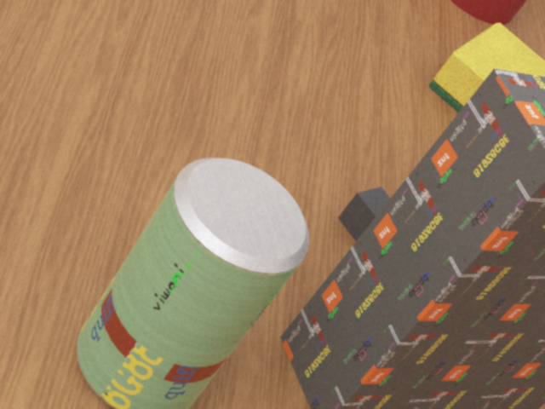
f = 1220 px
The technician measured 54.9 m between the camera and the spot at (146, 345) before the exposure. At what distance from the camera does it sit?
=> 54.9 m can't be right. It looks like about 54.9 cm.
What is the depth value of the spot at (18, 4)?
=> approx. 75.9 cm
